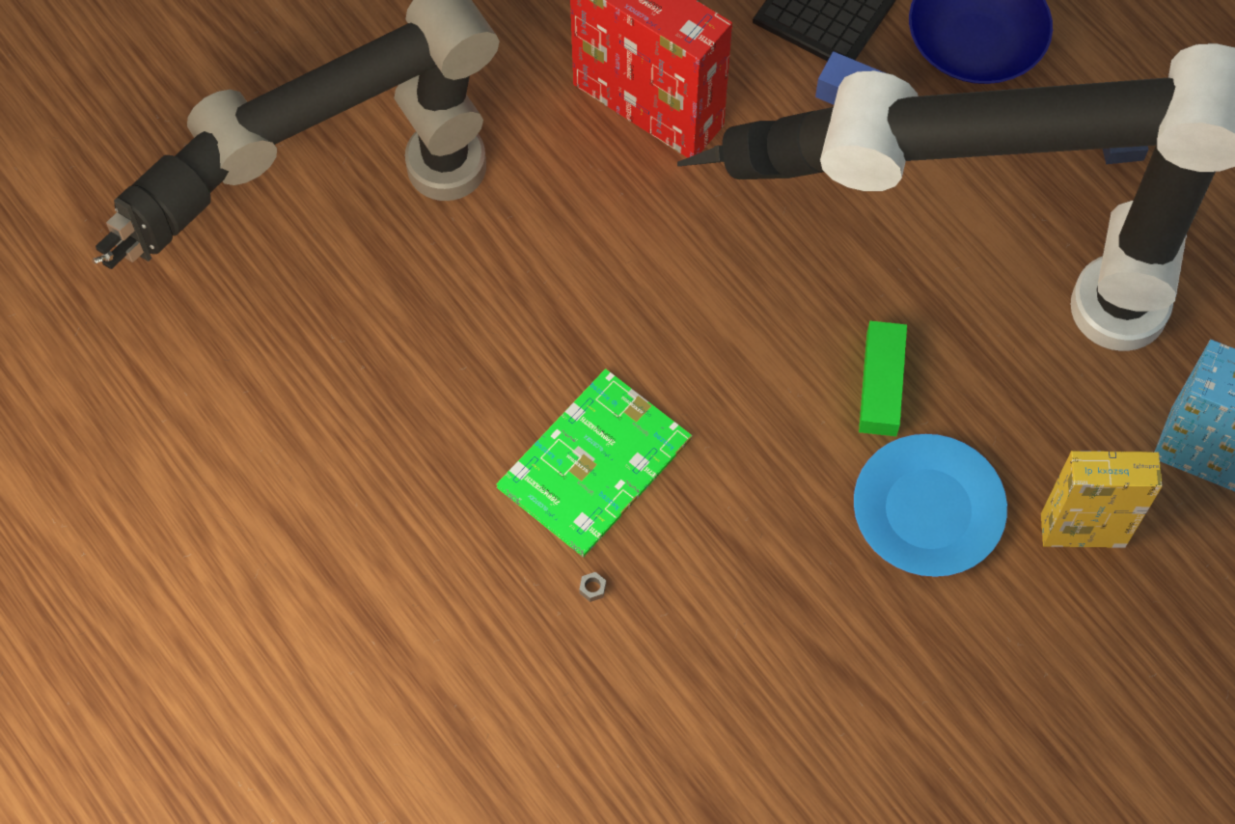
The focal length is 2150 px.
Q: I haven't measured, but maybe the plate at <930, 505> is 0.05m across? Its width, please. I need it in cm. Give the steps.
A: Distance ≈ 229.7 cm
Edge pixels: (854, 505), (1006, 505)
Size in the image = 1006 - 854 = 152 px
True size = distance * size in the image / focal length = 229.7 * 152 / 2150 = 16.2 cm
